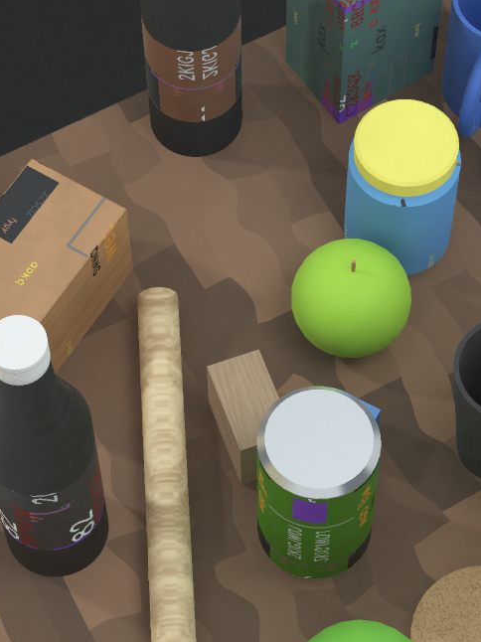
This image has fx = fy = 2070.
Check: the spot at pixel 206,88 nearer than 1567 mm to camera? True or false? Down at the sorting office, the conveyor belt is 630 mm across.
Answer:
true
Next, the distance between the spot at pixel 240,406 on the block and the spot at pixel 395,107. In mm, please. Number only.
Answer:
199
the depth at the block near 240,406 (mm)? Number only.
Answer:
1194
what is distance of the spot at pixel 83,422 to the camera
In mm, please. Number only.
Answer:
1079
